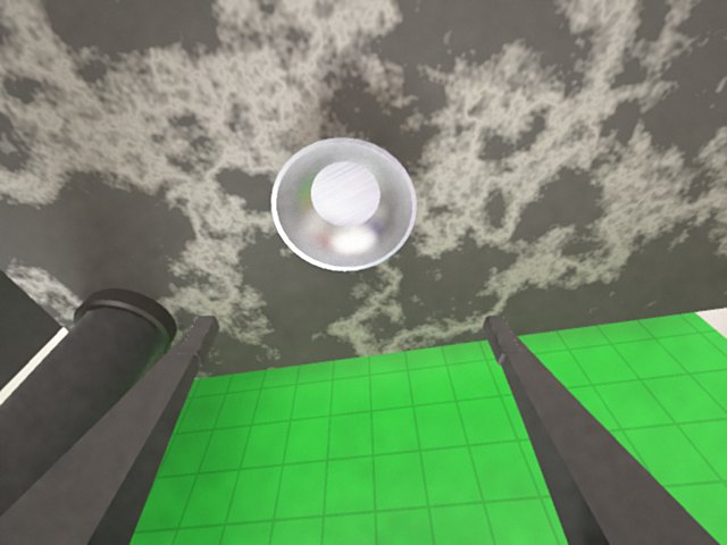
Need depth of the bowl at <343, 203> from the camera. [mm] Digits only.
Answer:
264
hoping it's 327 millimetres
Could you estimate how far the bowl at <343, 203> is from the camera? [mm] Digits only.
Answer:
264
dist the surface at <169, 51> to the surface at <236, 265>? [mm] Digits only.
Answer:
166
